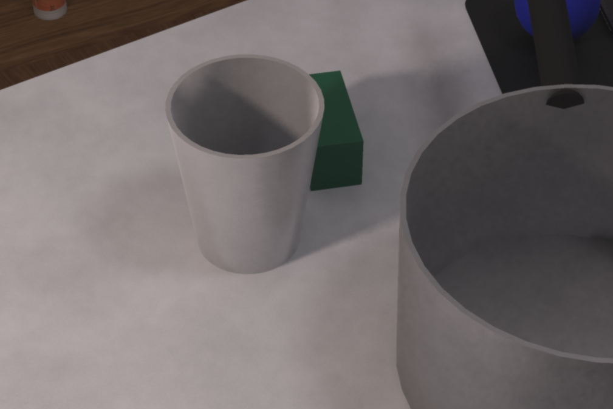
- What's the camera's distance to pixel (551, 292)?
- 95.4 centimetres
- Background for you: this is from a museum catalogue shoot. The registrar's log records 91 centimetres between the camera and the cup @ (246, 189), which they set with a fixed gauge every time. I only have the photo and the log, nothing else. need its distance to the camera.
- 91 centimetres
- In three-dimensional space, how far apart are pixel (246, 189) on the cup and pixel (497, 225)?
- 16 centimetres
